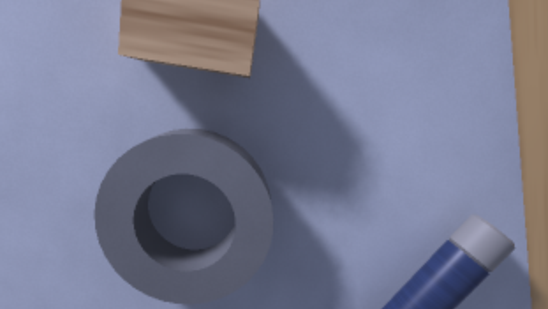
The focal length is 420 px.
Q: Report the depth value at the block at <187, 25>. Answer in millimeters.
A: Close to 116mm.
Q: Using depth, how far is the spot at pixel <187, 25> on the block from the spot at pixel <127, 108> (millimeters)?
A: Roughly 42mm.
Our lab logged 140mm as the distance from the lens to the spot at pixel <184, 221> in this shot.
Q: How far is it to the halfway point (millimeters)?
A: That would be 70mm.
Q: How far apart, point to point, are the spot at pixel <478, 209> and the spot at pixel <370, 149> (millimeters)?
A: Straight line: 44mm.
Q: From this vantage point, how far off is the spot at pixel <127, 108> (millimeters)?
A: The depth is 134mm.
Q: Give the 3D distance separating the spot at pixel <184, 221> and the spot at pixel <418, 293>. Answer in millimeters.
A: Straight line: 81mm.
